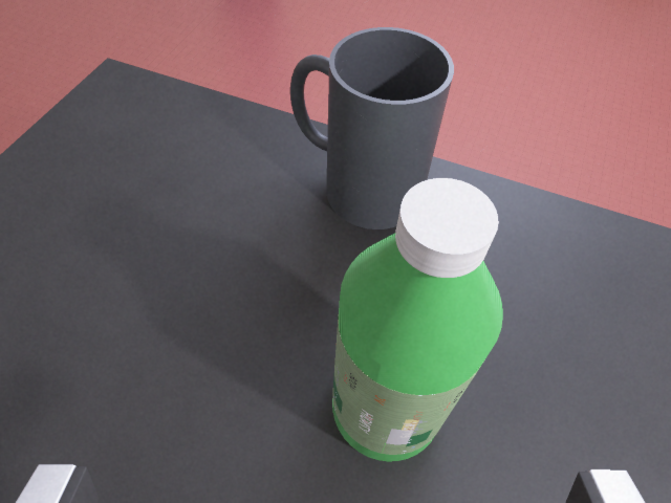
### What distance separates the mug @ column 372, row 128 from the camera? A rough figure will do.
30 cm.

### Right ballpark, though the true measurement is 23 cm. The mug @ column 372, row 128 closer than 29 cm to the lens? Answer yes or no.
Yes.

